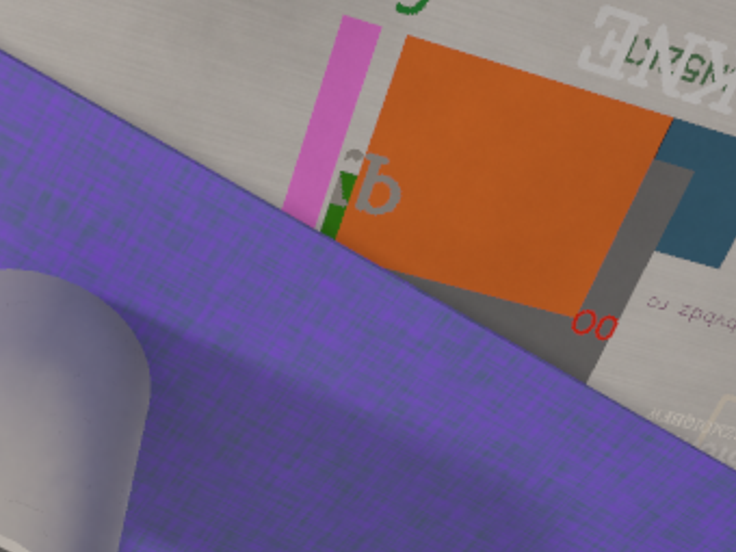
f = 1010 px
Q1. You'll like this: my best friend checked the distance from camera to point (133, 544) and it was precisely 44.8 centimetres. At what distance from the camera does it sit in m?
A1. 0.448

